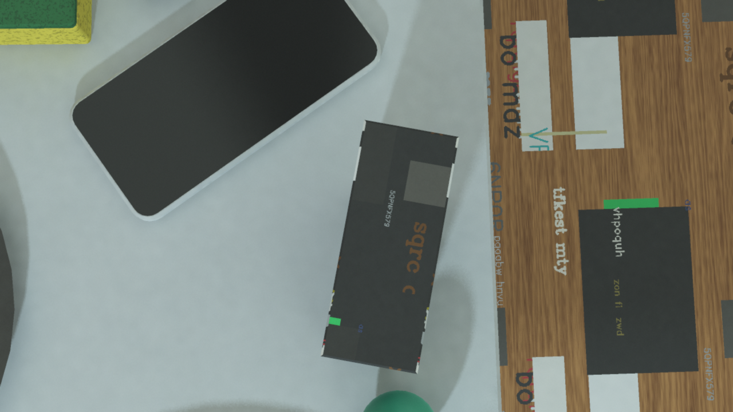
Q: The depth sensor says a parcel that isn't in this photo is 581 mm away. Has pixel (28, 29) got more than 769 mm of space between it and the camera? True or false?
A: false
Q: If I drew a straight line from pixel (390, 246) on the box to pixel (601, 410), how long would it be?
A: approximately 920 mm
